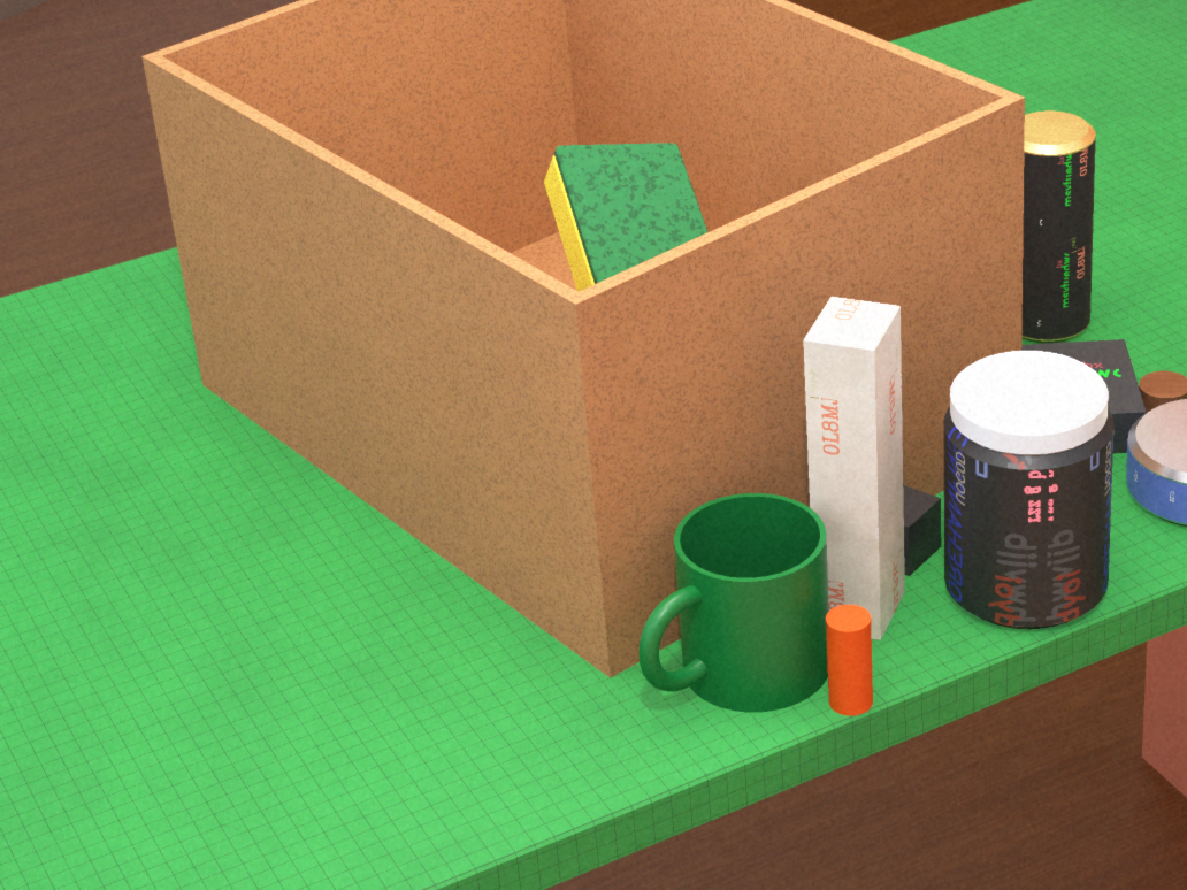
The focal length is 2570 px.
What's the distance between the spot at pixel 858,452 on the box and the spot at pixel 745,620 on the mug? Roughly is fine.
10 cm

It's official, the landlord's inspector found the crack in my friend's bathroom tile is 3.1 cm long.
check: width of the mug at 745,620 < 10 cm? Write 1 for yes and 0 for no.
1

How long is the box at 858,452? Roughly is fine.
16 cm

